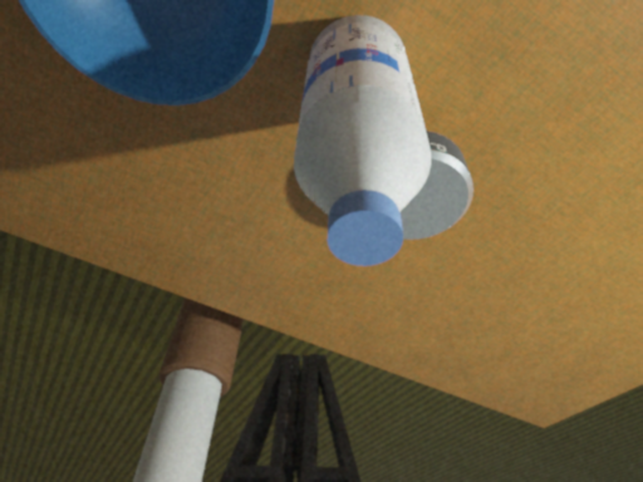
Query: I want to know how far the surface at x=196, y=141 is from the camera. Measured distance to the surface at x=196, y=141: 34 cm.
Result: 34 cm
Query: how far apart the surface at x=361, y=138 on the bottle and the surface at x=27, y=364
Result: 233.8 cm
